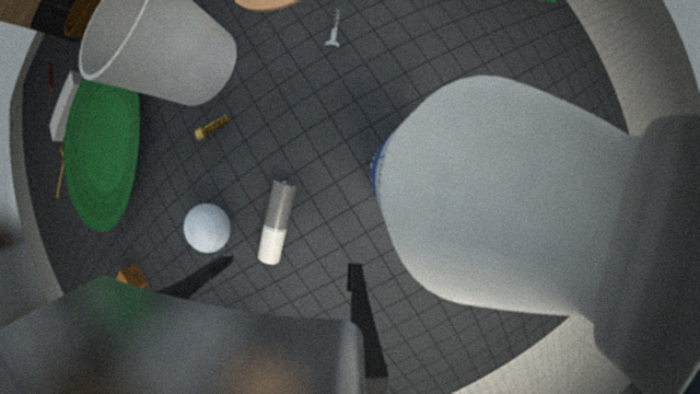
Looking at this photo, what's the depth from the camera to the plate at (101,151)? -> Around 199 mm.
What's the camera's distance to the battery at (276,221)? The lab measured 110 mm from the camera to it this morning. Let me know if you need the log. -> 110 mm.
